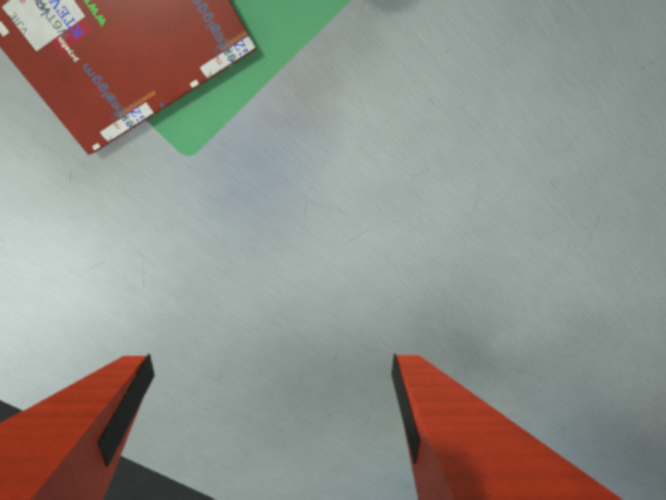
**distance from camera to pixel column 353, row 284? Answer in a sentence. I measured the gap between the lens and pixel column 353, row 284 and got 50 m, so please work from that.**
I think there's been a mix-up: it looks like 50.2 centimetres, not 50 m.

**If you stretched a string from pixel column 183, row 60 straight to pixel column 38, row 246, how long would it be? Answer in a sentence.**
That's roughly 28.5 centimetres.

